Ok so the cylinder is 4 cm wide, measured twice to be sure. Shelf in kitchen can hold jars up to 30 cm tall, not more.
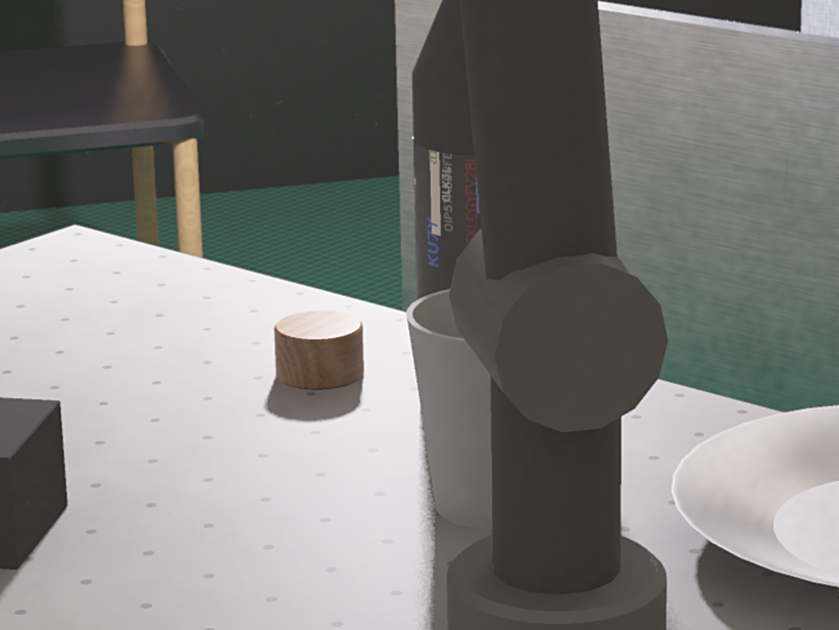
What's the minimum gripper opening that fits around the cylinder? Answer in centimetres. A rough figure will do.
4
